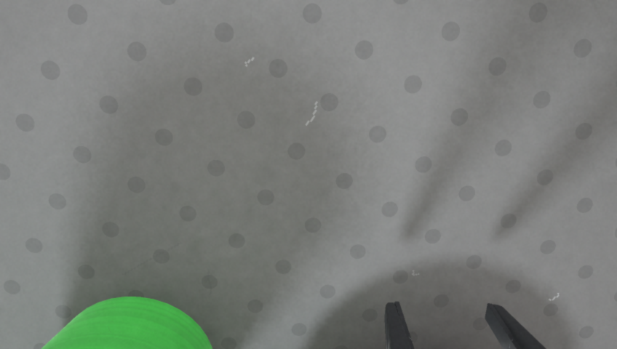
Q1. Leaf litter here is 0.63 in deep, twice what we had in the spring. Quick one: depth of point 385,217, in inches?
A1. 6

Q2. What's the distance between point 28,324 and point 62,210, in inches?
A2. 2

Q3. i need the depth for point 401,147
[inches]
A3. 6

